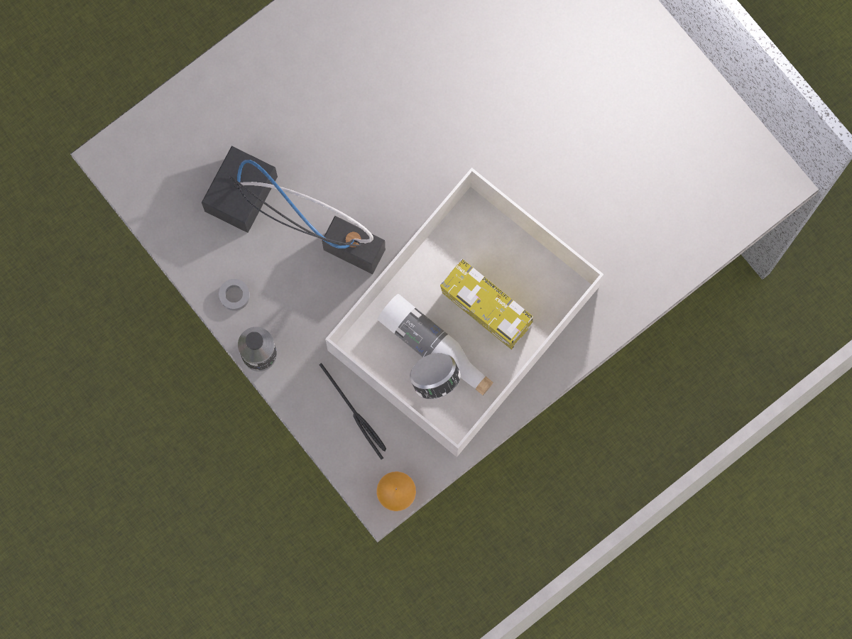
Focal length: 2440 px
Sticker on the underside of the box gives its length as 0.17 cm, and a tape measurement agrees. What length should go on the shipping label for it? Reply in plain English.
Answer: 0.17 cm can't be right. It looks like about 0.17 m.
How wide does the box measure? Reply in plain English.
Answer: Probably around 0.07 m.
